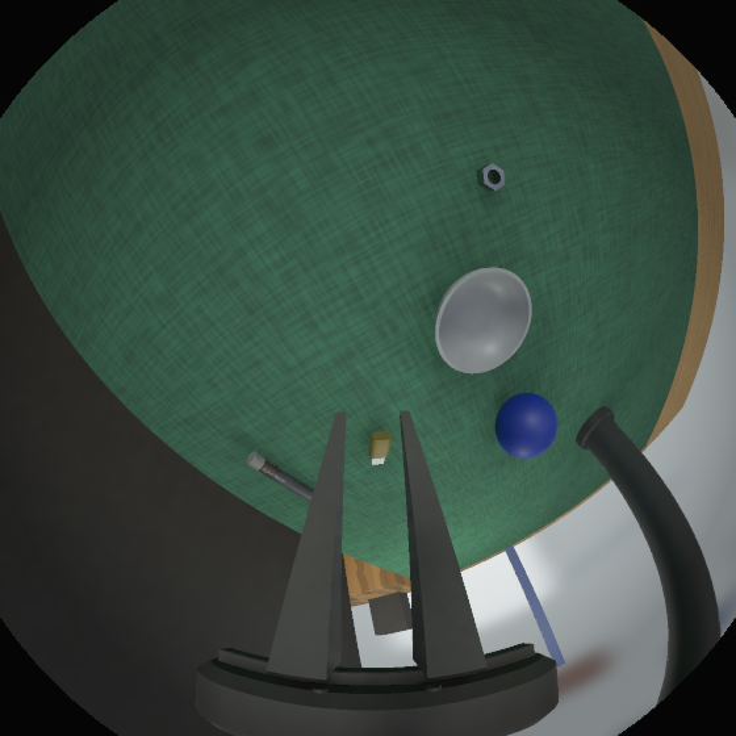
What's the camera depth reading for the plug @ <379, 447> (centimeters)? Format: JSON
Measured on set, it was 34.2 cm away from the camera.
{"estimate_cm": 34.2}

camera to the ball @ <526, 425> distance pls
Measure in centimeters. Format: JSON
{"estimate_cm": 29.8}

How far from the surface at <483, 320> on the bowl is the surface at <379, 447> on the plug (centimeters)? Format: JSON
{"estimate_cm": 19.9}

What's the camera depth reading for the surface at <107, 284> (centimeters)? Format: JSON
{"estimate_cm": 19}

